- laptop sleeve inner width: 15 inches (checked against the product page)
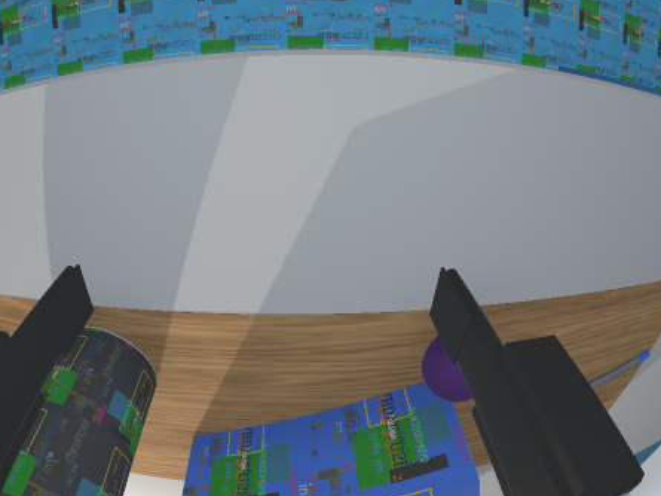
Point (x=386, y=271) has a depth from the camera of 7 inches.
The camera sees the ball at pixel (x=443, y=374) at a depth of 7 inches.
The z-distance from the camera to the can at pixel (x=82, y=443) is 5 inches.
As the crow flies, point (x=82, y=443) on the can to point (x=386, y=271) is 6 inches.
